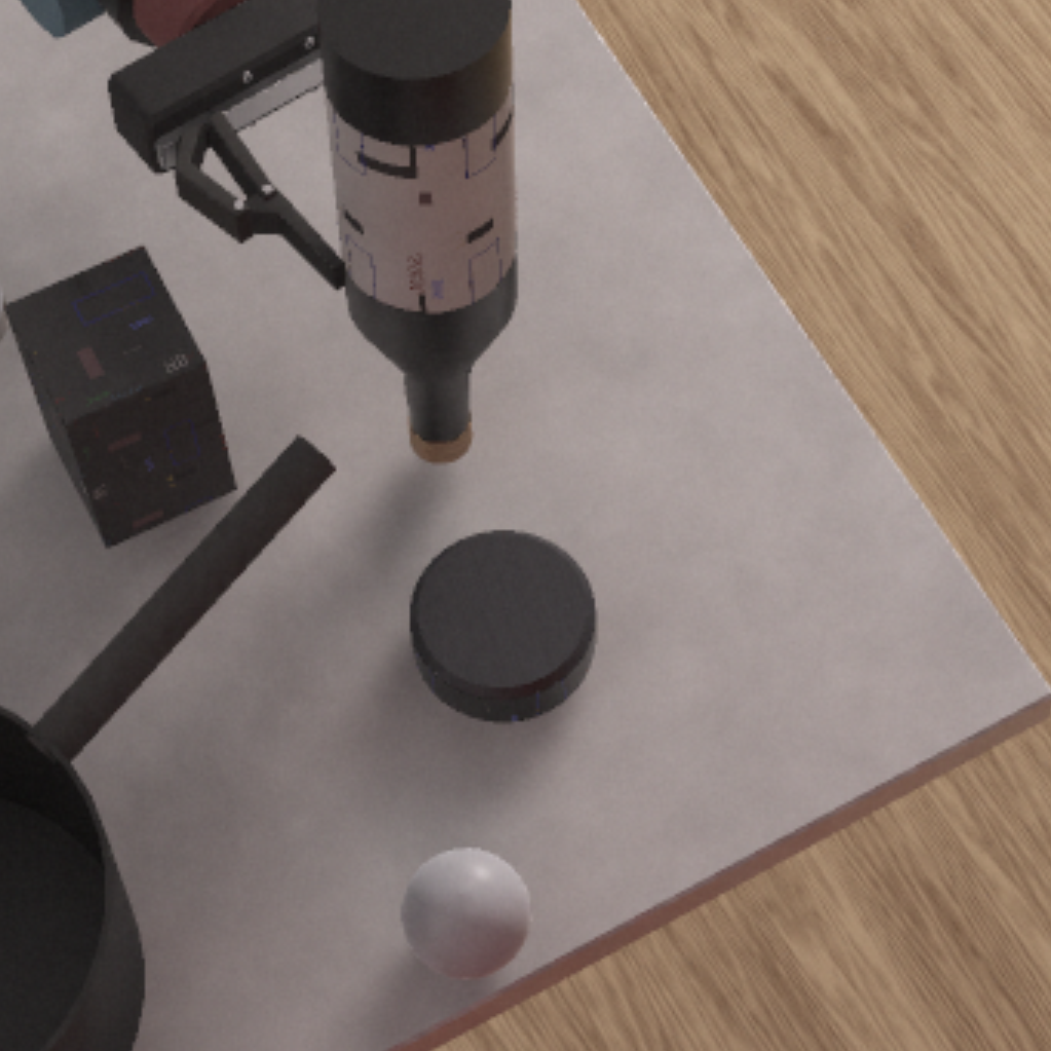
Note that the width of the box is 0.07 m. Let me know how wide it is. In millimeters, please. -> 70
